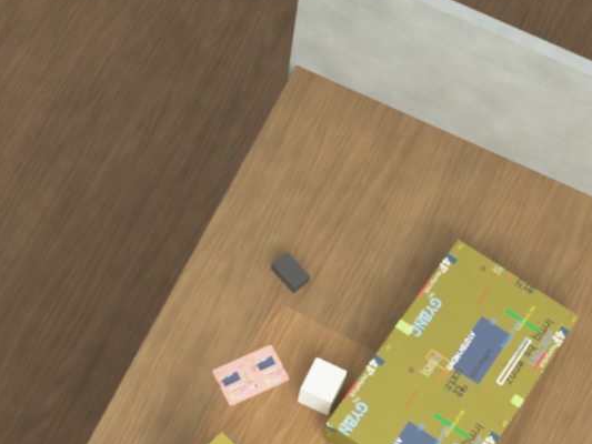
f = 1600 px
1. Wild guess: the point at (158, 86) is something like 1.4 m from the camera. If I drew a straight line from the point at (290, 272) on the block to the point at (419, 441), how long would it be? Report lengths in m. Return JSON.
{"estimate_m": 0.3}
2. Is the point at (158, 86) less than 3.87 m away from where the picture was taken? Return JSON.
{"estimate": true}
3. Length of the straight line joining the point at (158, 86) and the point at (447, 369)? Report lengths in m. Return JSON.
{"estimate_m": 1.19}
